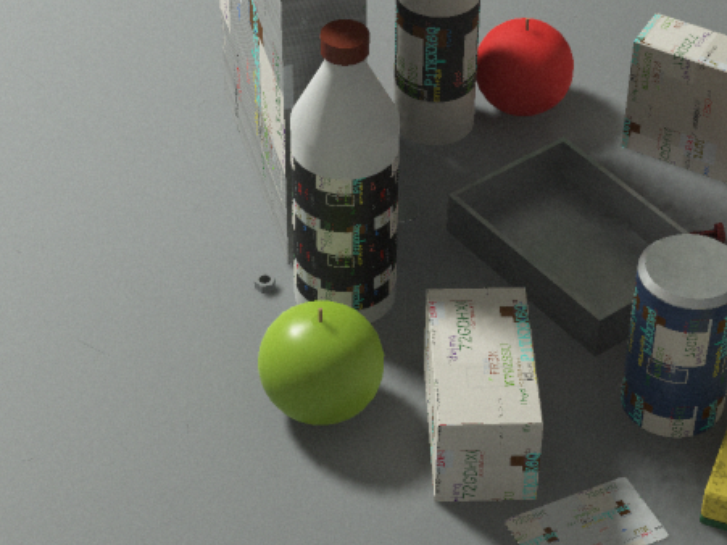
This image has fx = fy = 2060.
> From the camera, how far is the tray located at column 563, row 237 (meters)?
1.44 meters.
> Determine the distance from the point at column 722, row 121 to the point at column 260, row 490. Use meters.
0.44 meters.
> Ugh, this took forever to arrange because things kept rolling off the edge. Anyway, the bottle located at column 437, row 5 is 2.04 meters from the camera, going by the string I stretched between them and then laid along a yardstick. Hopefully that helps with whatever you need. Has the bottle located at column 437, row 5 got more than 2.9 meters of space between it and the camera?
No.
